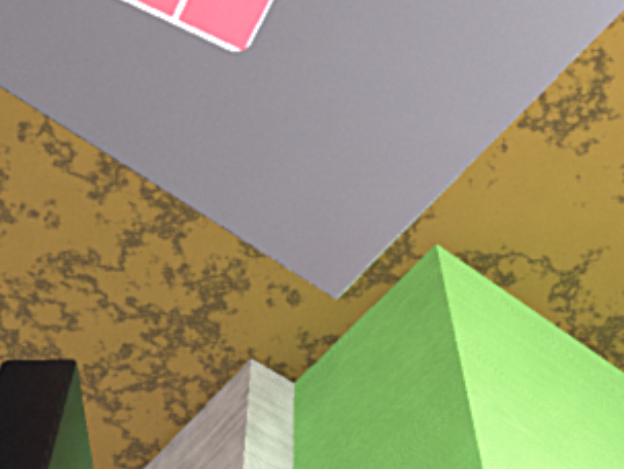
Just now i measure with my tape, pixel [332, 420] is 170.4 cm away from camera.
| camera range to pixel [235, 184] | 64.1 cm |
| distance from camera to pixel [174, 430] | 198.8 cm |
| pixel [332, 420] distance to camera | 170.4 cm |
